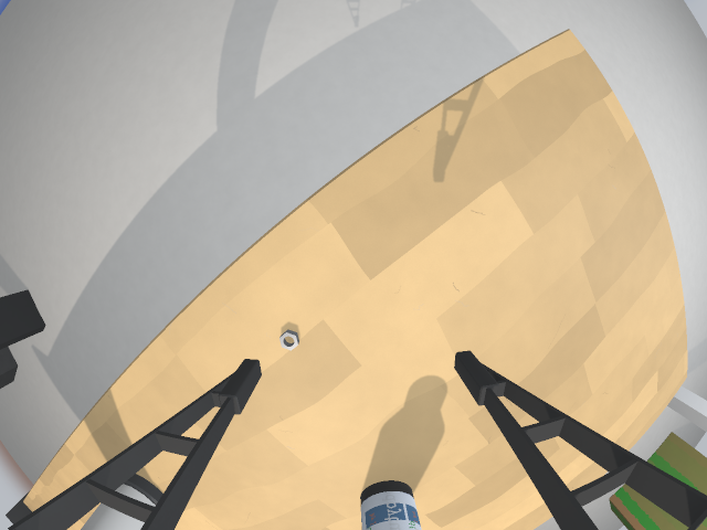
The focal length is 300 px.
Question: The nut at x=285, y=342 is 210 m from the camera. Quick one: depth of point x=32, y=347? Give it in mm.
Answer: I'd say 1021 millimeters.

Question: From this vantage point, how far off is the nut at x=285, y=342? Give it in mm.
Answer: About 214 millimeters, going by the photo. Is 210 m a typo?

